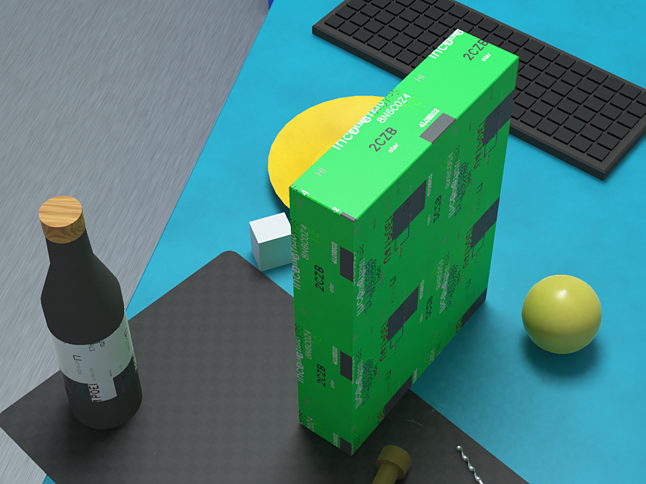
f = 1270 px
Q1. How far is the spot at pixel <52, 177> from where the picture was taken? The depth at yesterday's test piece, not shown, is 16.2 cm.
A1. 238 cm.

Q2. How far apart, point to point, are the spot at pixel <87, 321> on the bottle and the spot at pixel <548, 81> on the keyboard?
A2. 58 cm.

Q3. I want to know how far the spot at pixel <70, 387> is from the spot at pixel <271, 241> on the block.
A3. 22.6 cm.

